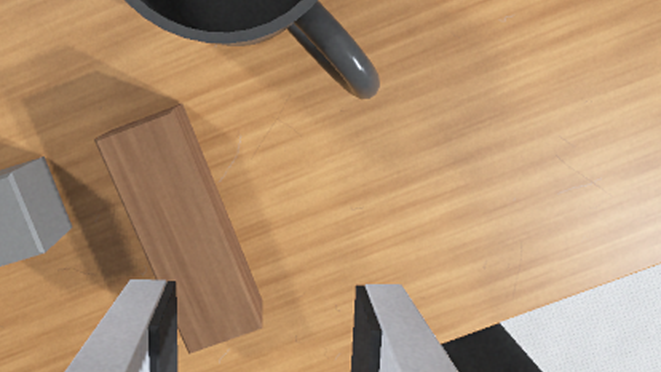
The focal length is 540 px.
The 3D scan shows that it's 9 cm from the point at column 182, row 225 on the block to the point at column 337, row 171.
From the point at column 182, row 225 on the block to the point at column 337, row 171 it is 9 cm.
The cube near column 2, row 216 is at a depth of 24 cm.
